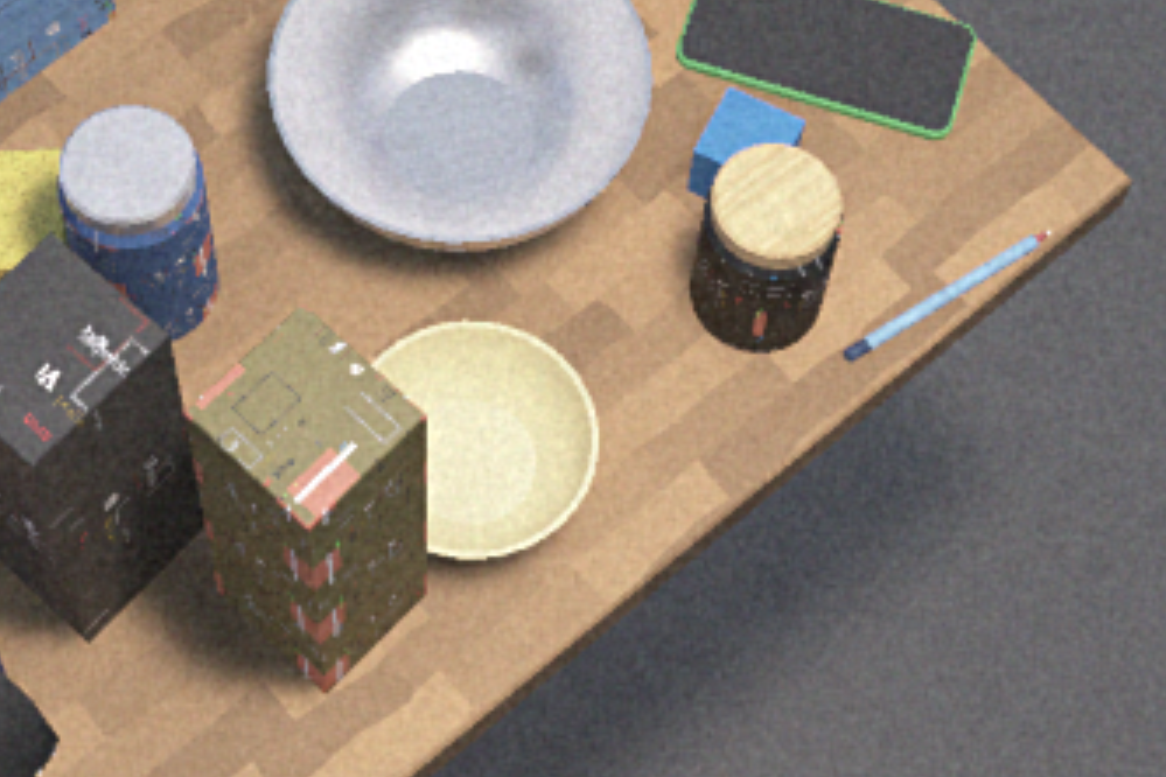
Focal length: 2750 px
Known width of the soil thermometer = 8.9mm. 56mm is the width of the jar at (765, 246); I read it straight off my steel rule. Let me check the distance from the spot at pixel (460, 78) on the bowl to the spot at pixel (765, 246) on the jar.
207mm
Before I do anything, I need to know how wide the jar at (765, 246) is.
56mm
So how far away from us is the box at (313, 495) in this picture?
992mm
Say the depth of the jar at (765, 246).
1150mm
